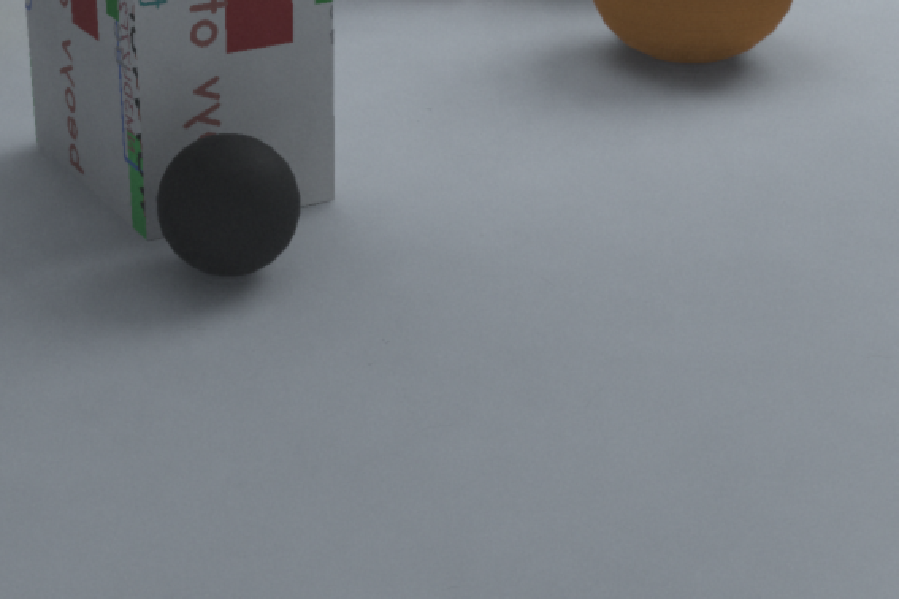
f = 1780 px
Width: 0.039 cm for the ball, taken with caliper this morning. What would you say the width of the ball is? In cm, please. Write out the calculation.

0.039 cm can't be right, so I'll go by the picture.
Distance from the camera ≈ 48.3 cm
Opposite edges: (157, 205), (300, 205)
Span in pixels = 300 - 157 = 143 px
True span = distance from the camera · span in pixels / focal length = 48.3 · 143 / 1780 = 3.9 cm
